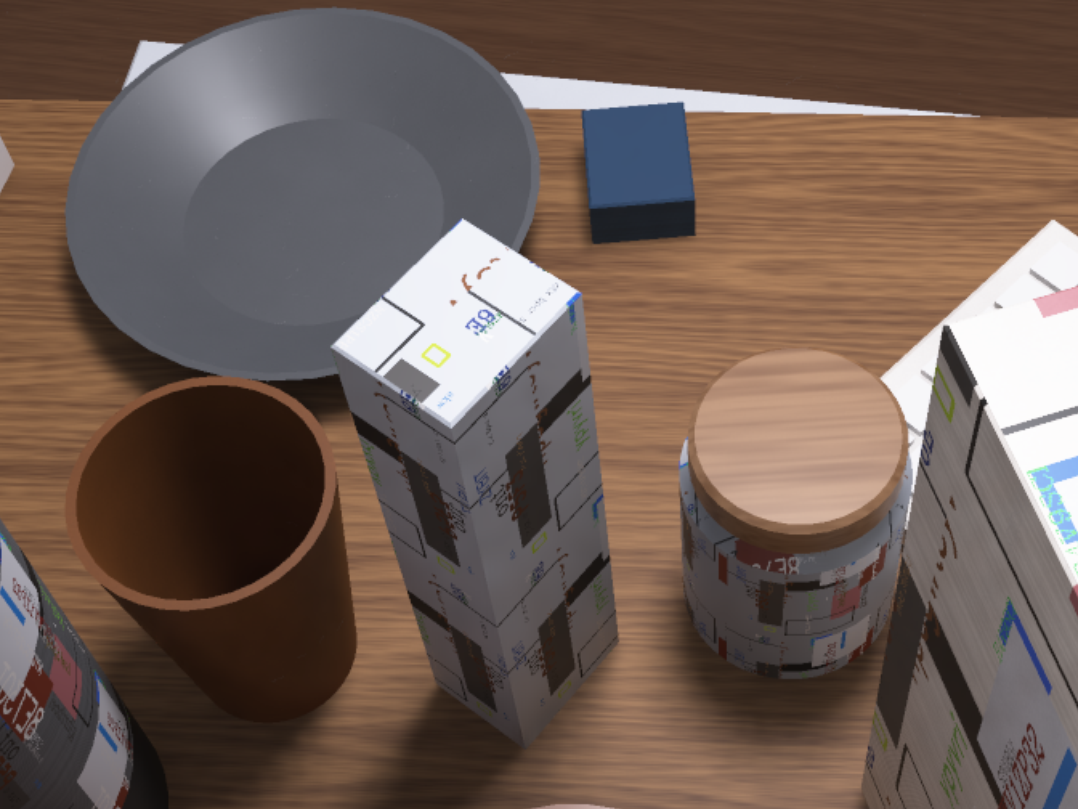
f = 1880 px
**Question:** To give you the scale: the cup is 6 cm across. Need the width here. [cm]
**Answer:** 6 centimeters.

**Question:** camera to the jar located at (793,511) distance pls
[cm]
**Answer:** 43.8 centimeters.

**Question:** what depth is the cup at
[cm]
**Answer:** 49.9 centimeters.

